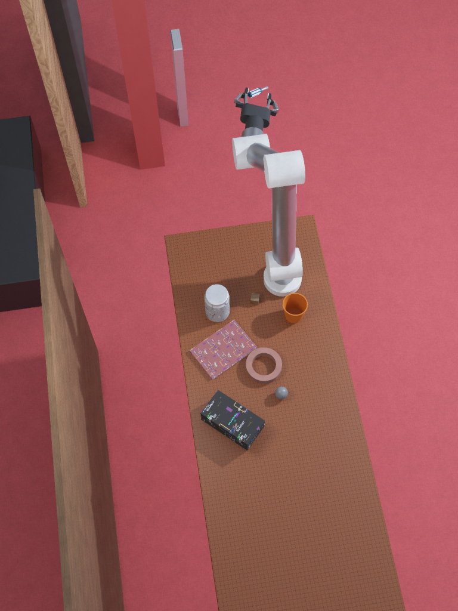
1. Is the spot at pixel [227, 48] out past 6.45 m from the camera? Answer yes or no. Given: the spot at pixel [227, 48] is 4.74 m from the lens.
No
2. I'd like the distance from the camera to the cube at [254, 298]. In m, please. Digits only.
3.01
